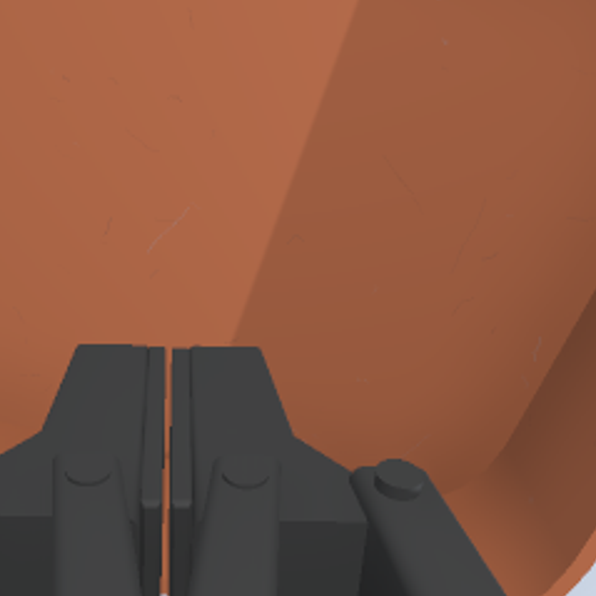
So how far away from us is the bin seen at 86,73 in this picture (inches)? 8.7
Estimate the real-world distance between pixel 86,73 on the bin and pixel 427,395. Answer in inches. 6
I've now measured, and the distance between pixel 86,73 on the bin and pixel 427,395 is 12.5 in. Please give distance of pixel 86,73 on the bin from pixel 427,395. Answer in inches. 12.5
